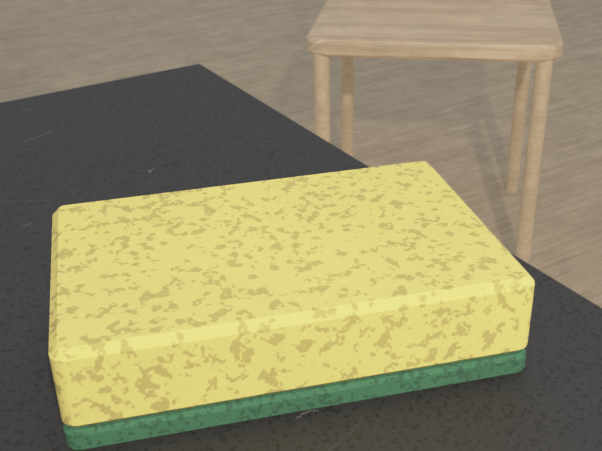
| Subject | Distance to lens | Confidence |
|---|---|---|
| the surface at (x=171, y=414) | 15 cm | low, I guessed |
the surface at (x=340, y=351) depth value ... 20 cm
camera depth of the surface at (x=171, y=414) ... 20 cm
